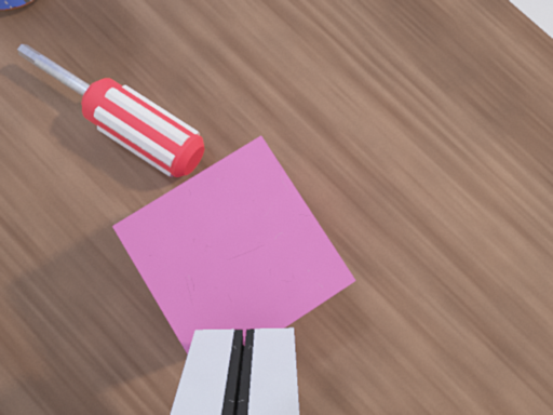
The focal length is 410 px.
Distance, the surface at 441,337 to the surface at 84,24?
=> Around 8.7 in
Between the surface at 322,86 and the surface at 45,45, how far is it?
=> Around 5.3 in
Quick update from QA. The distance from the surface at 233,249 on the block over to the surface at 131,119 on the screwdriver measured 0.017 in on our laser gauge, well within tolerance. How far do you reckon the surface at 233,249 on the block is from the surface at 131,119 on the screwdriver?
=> About 3.1 in, going by the photo. Is 0.017 in a typo?
